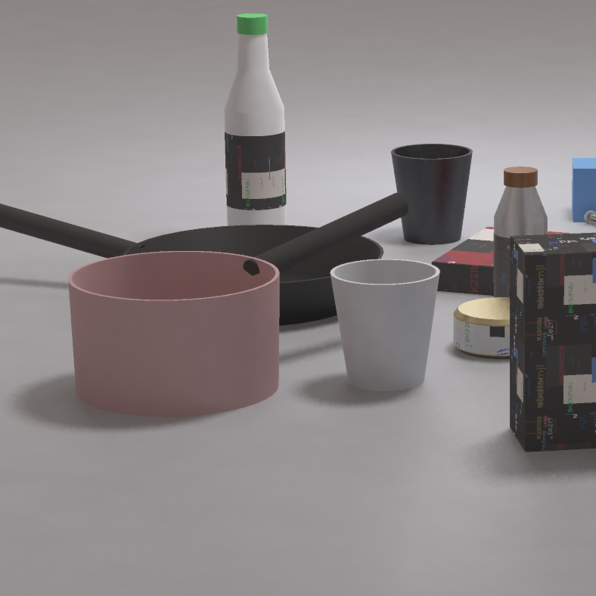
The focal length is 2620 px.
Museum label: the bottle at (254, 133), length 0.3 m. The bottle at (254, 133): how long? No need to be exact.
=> 0.3 m
